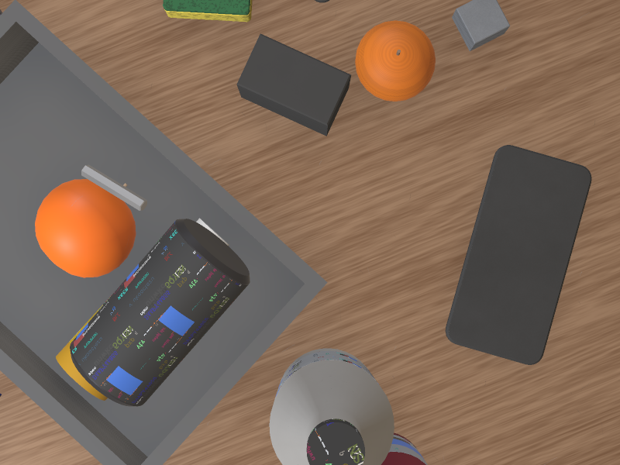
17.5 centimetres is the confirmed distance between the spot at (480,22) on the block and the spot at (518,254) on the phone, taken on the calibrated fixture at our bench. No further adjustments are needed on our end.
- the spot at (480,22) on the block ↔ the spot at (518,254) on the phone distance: 17.5 centimetres
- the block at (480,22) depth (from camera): 88.1 centimetres
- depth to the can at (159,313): 77.6 centimetres
